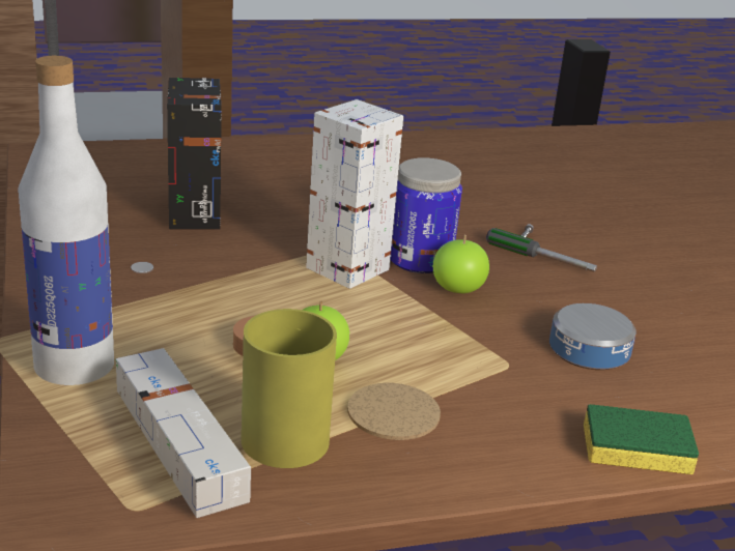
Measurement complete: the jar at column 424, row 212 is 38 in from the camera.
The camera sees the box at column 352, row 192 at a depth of 36 in.
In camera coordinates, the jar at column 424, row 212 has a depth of 38 in.
